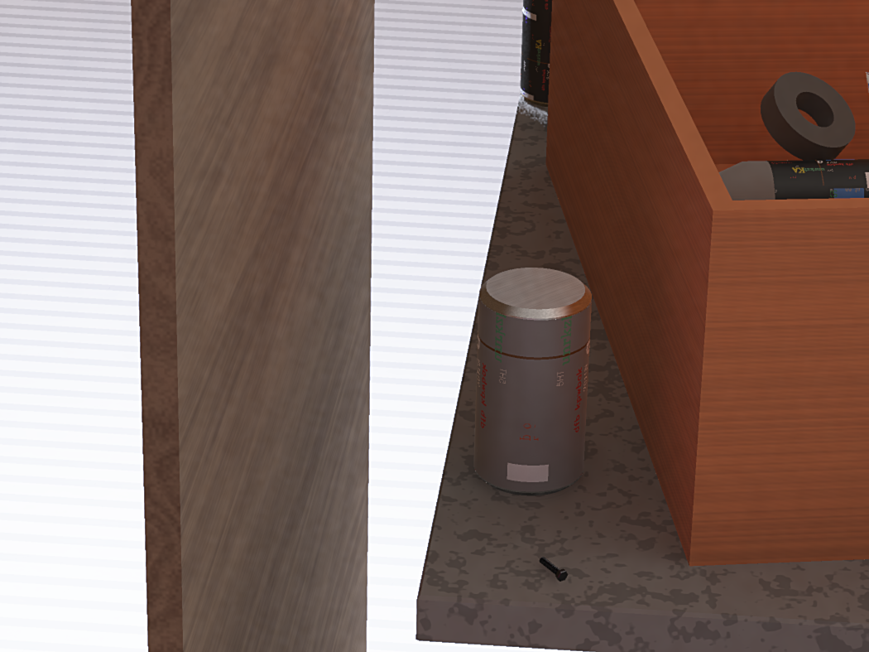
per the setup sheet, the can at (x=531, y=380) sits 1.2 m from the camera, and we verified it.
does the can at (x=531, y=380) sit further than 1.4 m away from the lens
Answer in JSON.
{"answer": false}
